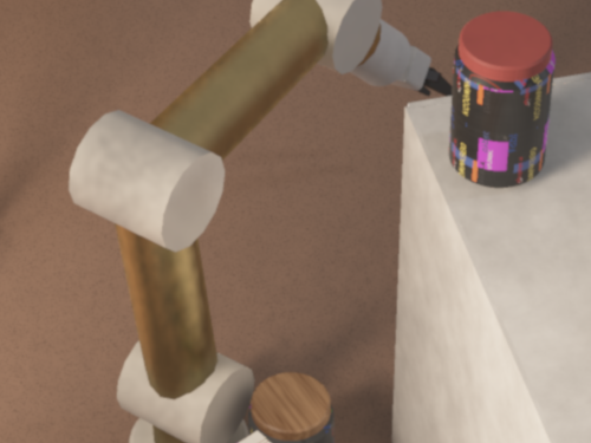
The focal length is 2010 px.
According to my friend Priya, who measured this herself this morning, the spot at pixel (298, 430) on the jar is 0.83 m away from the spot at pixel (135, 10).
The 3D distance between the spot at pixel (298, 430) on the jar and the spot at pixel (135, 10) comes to 0.83 m.
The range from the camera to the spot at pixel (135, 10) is 2.55 m.
